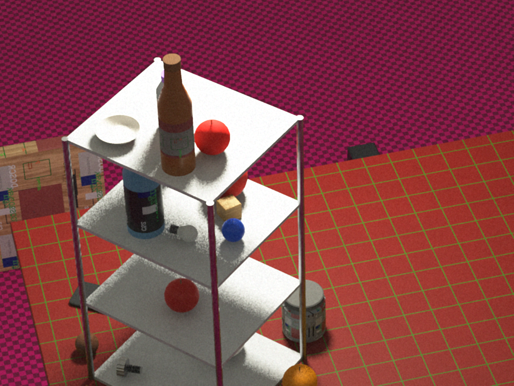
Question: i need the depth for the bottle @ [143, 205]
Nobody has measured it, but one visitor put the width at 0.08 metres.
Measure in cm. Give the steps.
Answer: Real span ≈ 6.9 cm
Opposite edges: (124, 204), (163, 201)
Span in the image = √((163 - 124)² + (204 - 201)²) = 39 px
Focal length ≈ 2030 px
Depth = focal length · real span / span in the image = 2030 · 6.9 / 39 = 359.2 cm
